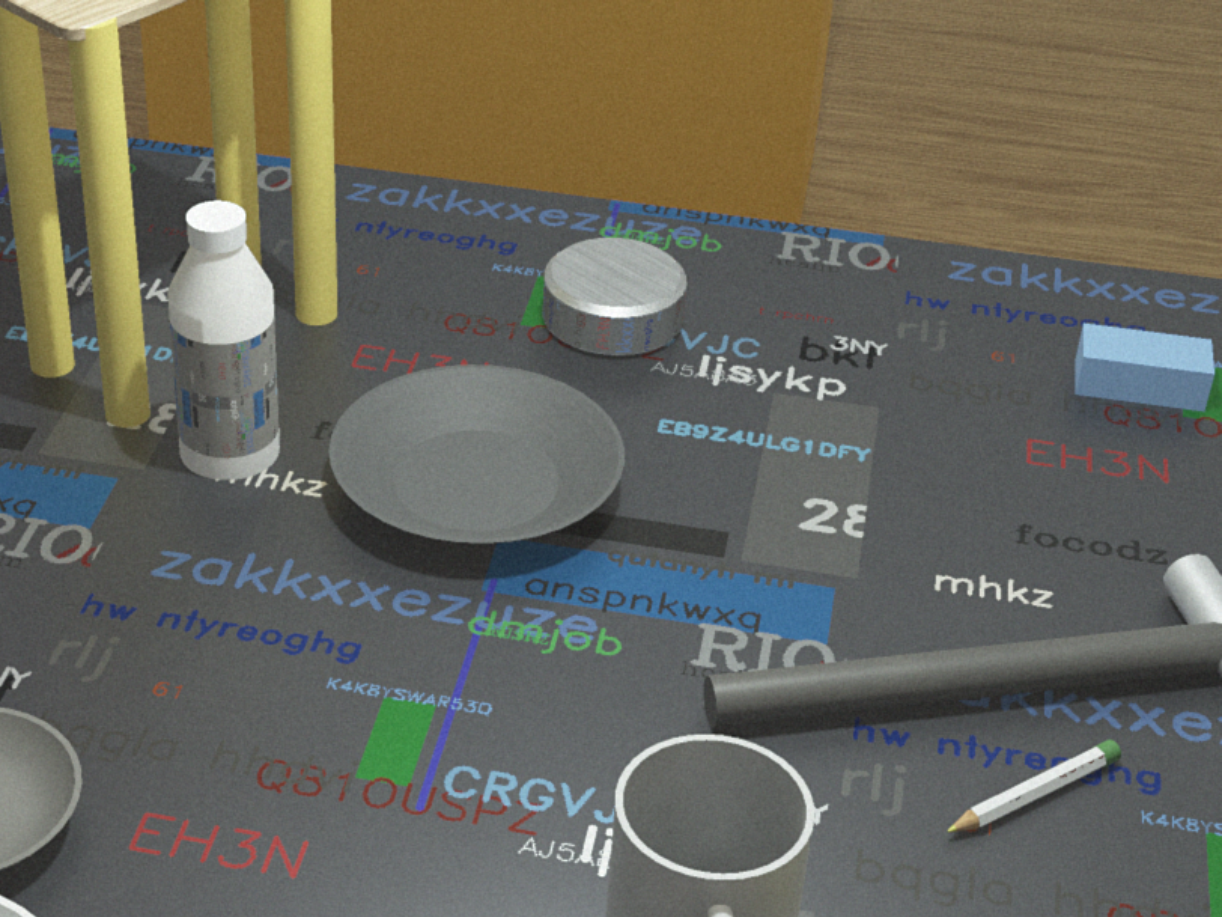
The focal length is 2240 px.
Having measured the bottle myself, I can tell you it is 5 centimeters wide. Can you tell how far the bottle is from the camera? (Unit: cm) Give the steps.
Real span = 5.0 cm, as given
Edge pixels: (172, 344), (274, 337)
Span in the image = √((274 − 172)² + (344 − 337)²) = 102 px
Distance = focal length × real span ÷ span in the image = 2240 × 5.0 ÷ 102 = 109.8 cm
